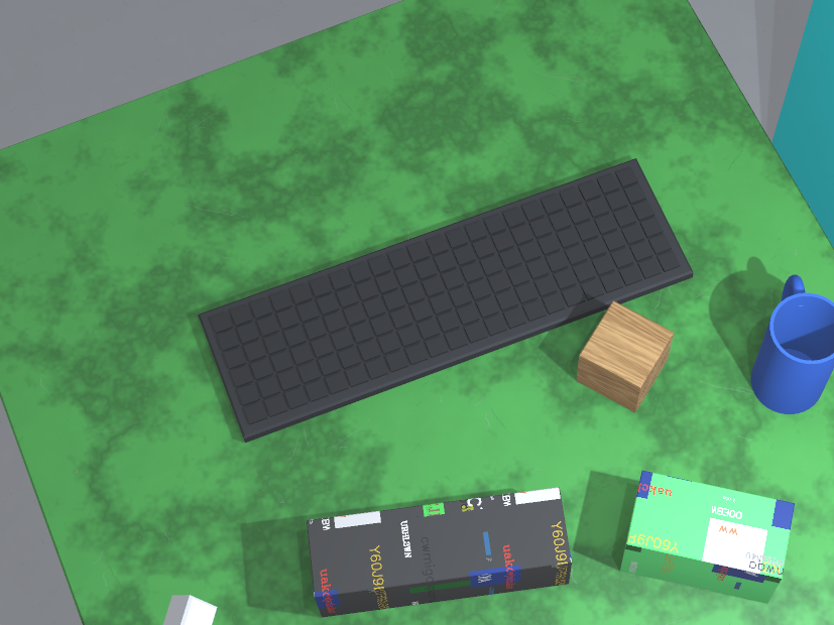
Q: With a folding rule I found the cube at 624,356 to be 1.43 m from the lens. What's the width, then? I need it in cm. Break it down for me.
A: Depth ≈ 143.0 cm (given)
Edges: (590, 338), (658, 374)
Apparent size = √((658 - 590)² + (374 - 338)²) = 77 px
Focal length ≈ 1650 px
Actual size = depth × apparent size / focal length = 143.0 × 77 / 1650 = 6.7 cm
